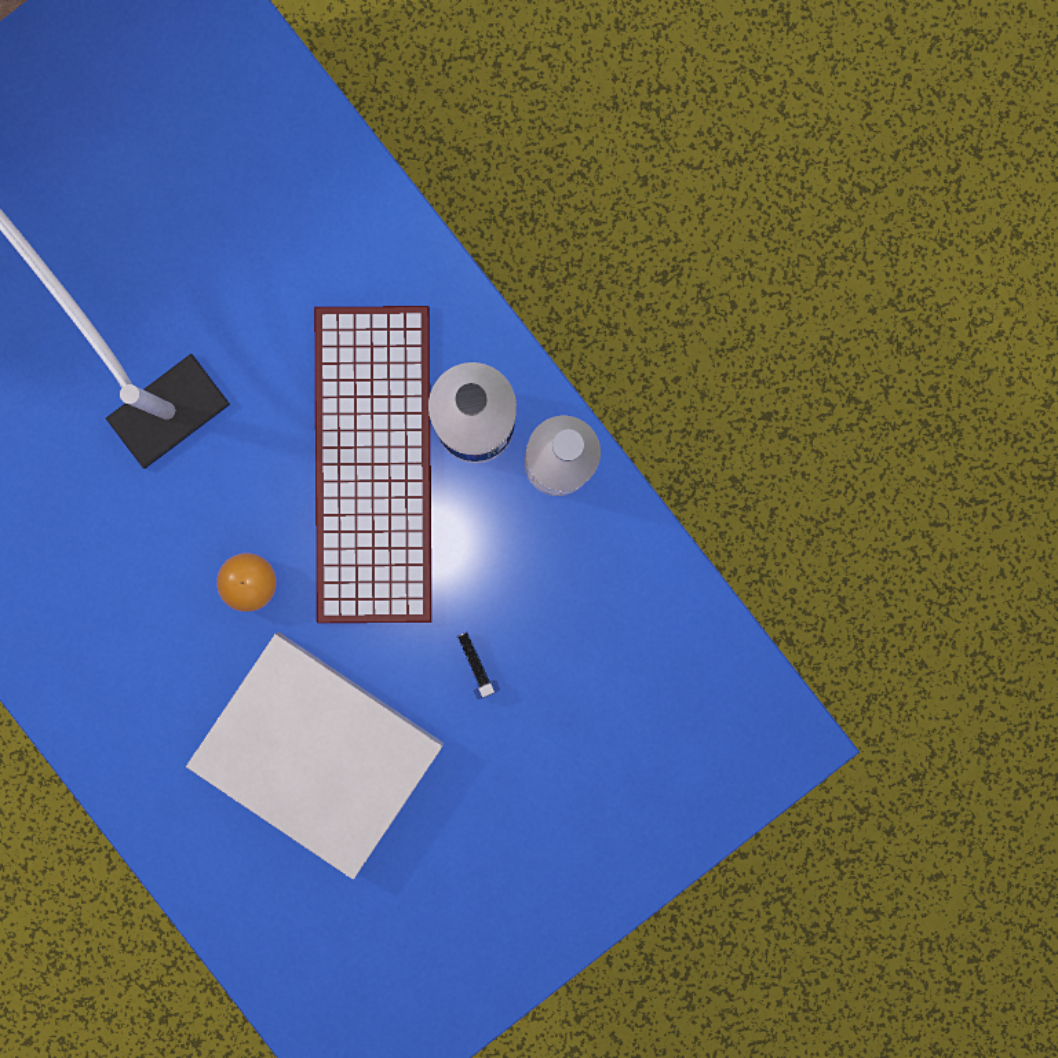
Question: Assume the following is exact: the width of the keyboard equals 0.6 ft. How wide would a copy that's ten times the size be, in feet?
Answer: 6 ft

